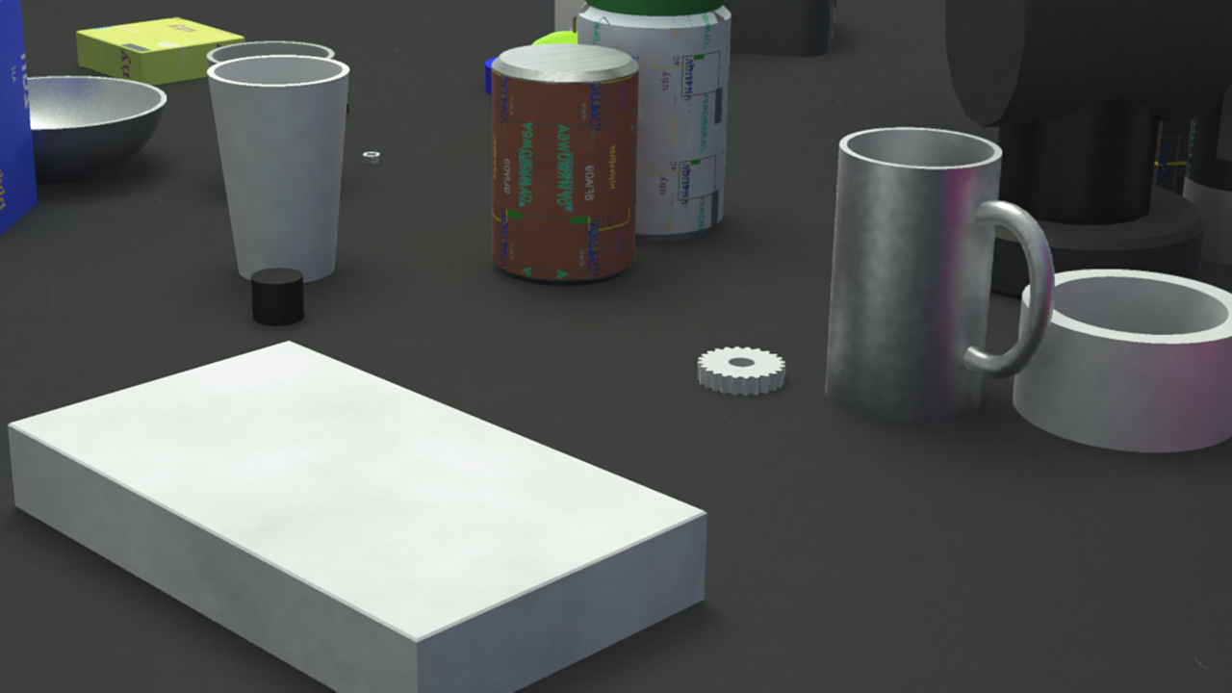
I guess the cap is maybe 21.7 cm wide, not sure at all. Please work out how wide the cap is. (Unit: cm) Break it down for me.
Distance from the camera ≈ 95.4 cm
Opposite edges: (252, 296), (303, 296)
Size in the image = 303 − 252 = 51 px
Focal length ≈ 2020 px
True size = distance from the camera × size in the image / focal length = 95.4 × 51 / 2020 = 2.4 cm
